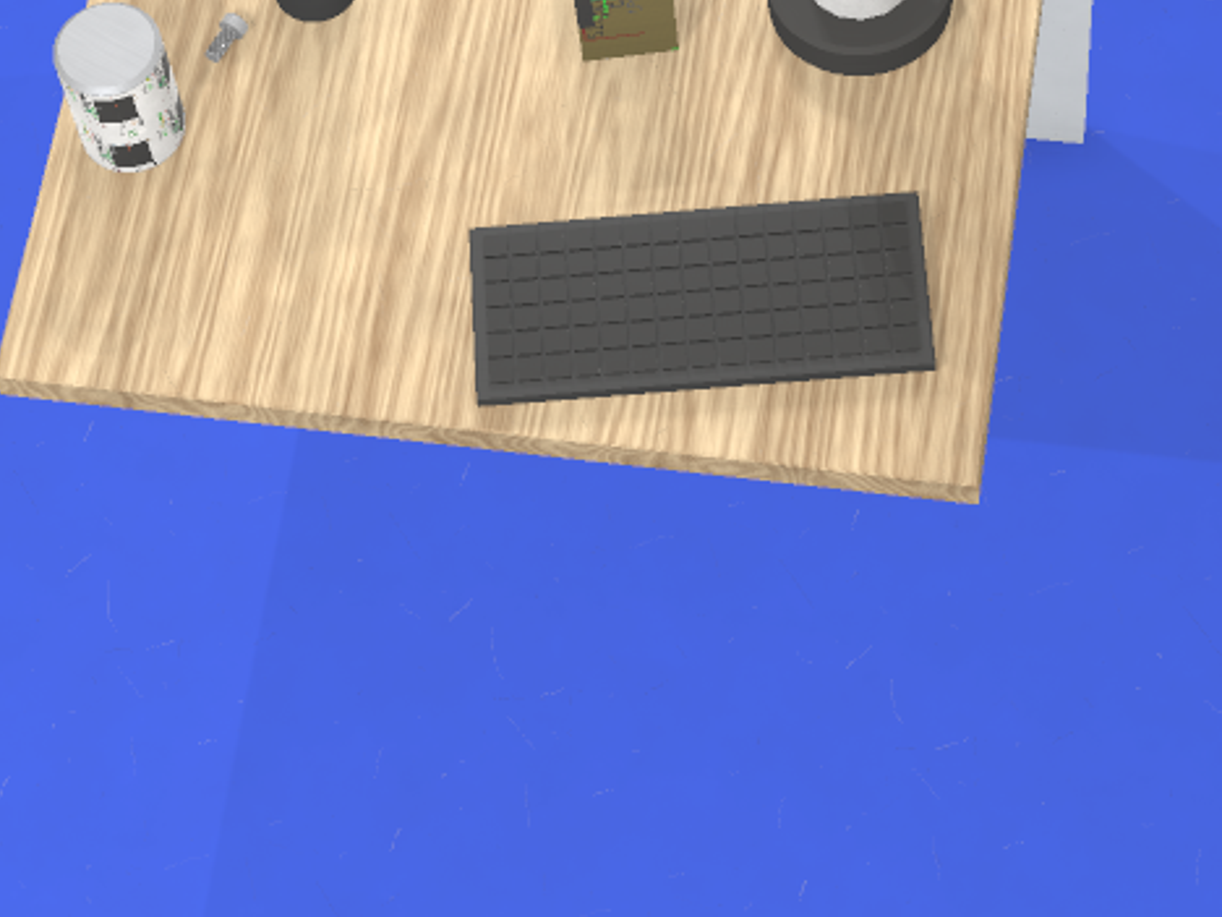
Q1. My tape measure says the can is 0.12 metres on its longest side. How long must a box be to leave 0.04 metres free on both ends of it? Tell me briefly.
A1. Going by the figure you gave, it's 0.2 metres.

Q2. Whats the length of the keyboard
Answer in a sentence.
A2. The true length of the keyboard, not its pixel size, is 0.29 metres.

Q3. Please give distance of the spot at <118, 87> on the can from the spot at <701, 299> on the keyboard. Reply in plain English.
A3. Straight-line distance, the spot at <118, 87> on the can to the spot at <701, 299> on the keyboard: 0.4 metres.

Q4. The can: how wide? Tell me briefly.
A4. The width of the can is 0.07 metres.

